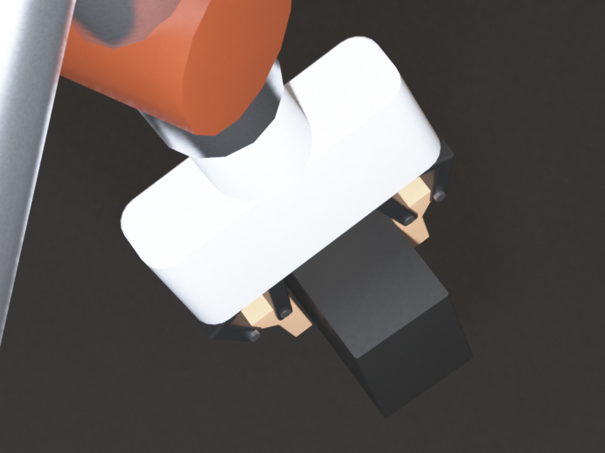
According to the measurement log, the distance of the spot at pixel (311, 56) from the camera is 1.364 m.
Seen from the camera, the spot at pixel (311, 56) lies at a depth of 1.364 m.
